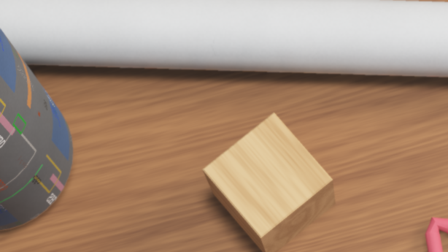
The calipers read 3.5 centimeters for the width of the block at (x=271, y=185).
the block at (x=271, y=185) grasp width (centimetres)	3.5
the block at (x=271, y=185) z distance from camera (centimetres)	44.1
